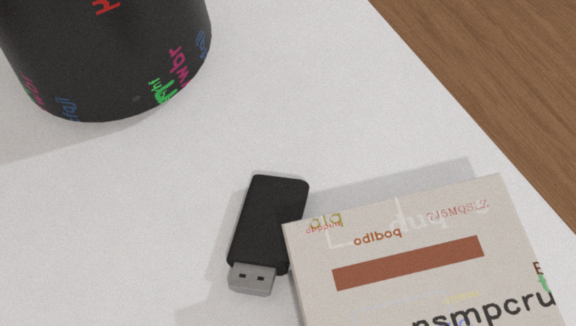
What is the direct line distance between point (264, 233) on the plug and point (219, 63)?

9 centimetres

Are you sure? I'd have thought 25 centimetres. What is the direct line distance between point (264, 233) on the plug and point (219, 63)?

9 centimetres

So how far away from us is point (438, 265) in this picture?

25 centimetres

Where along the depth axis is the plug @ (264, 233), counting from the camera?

29 centimetres

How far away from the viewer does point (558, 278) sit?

27 centimetres

